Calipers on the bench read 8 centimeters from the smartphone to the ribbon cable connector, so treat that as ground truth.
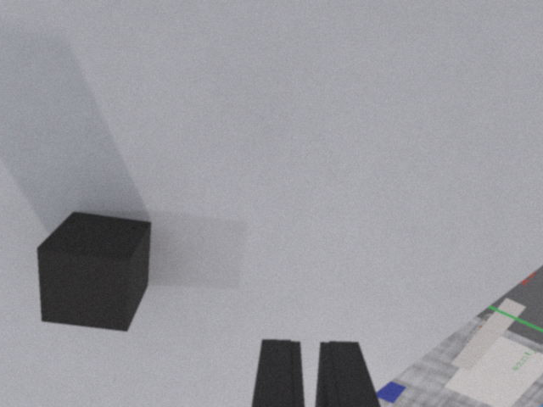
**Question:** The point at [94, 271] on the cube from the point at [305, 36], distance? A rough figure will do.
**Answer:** 14 centimeters

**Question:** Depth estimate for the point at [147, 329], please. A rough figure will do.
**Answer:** 26 centimeters

